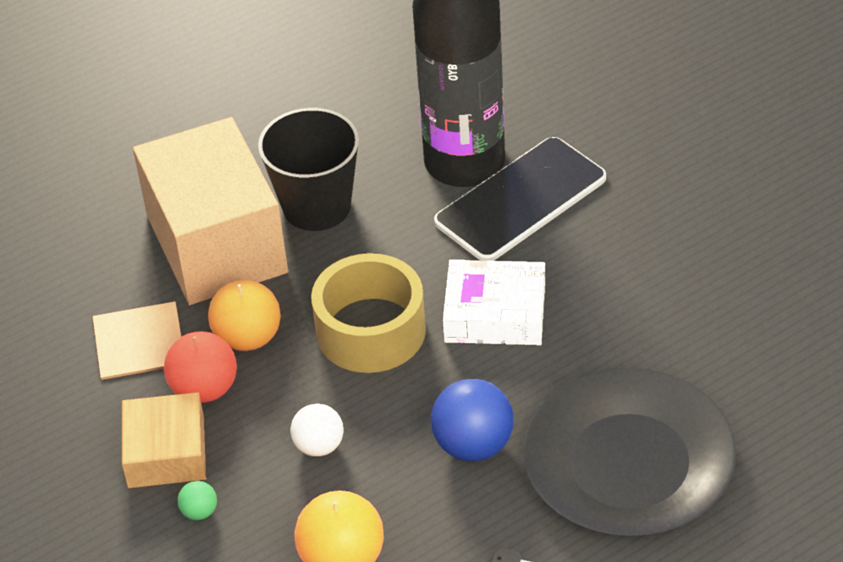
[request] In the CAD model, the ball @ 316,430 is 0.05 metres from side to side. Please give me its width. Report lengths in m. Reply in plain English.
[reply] 0.05 metres wide.
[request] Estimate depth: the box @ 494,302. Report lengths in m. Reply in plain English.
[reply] 2.25 metres from the camera.
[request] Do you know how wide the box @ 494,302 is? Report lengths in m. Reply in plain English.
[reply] 0.1 metres
